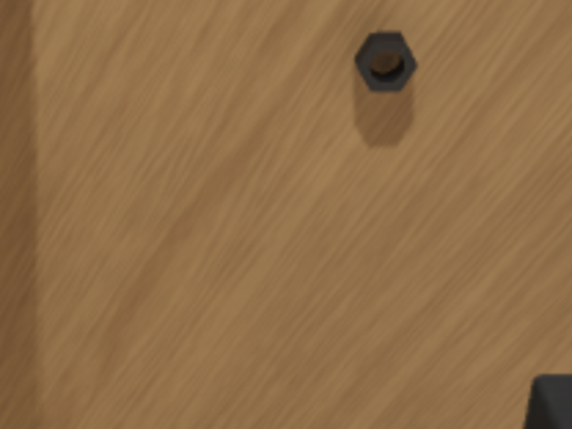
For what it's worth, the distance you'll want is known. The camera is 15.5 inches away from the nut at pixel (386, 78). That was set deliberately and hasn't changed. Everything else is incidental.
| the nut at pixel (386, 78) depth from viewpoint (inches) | 15.5 |
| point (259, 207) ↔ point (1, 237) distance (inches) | 3.9 |
